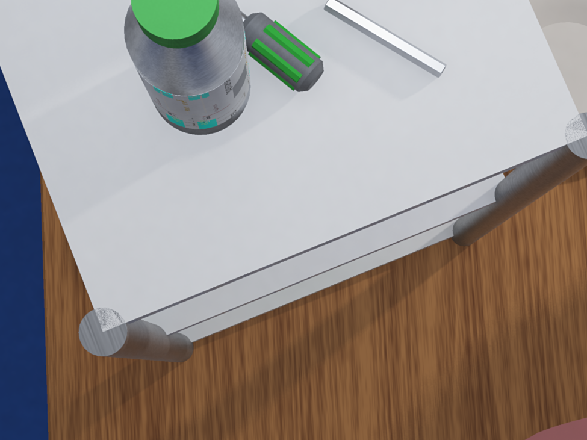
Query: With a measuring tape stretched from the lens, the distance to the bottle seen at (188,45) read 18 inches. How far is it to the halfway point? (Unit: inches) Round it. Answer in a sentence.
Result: Going by the figure you gave, it's 9 inches.
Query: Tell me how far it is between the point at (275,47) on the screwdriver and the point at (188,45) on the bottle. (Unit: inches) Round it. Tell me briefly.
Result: Straight line: 5 inches.
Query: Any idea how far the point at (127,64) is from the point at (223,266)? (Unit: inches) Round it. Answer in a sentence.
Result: It comes to 4 inches.
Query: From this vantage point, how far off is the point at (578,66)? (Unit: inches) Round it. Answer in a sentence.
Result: It's 40 inches away.
